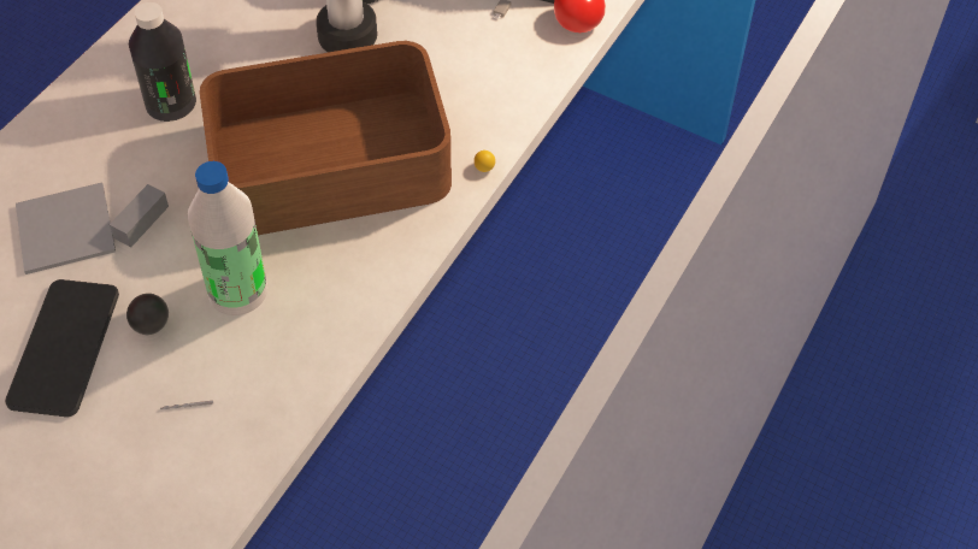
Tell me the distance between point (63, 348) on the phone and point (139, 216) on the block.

0.17 metres or so.

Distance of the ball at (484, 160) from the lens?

Estimated at 1.54 metres.

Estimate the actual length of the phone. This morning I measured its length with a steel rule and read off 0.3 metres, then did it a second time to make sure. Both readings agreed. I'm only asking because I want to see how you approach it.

According to the information above, 0.3 metres.

